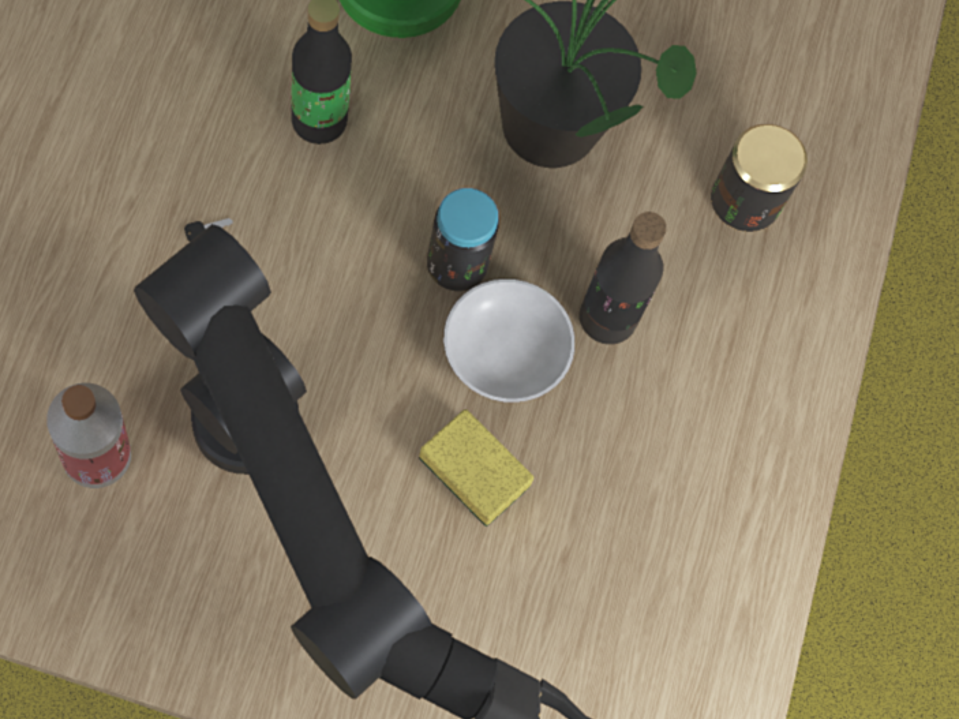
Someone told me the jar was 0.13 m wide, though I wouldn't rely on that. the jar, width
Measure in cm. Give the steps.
Depth: about 179.2 cm
Edges: (432, 232), (493, 247)
Span in pixels = sqrt((493 - 432)^2 + (247 - 232)^2) = 63 px
Focal length: about 1840 px
Actual span = depth * span in pixels / focal length = 179.2 * 63 / 1840 = 6.1 cm
